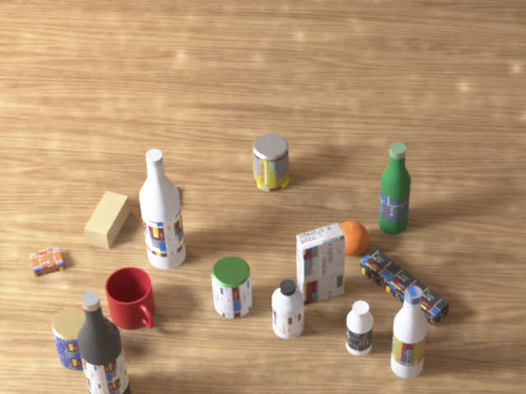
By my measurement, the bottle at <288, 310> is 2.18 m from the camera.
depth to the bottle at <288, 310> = 2.18 m
